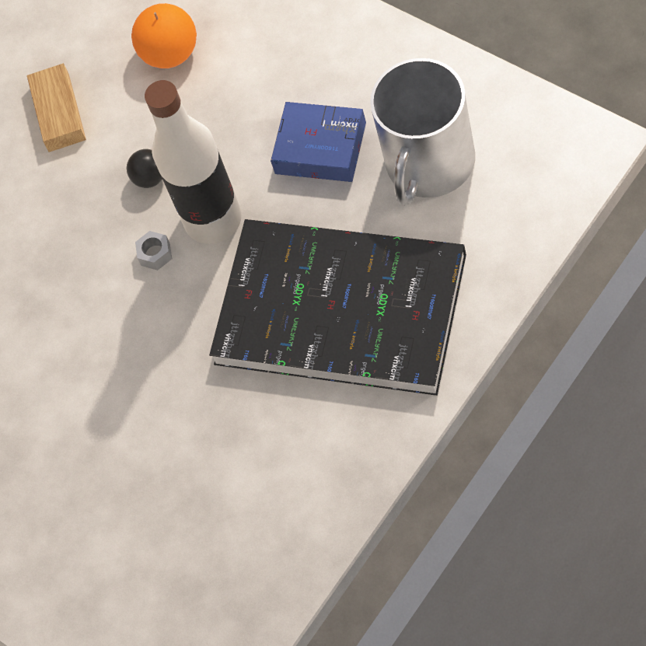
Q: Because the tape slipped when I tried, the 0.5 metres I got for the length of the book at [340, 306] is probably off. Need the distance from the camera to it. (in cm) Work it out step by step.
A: True size ≈ 22.3 cm
Edge pixels: (226, 289), (452, 320)
Apparent size = √((452 − 226)² + (320 − 289)²) = 228 px
Focal length ≈ 2000 px
Distance = focal length × true size ÷ apparent size = 2000 × 22.3 ÷ 228 = 195.6 cm
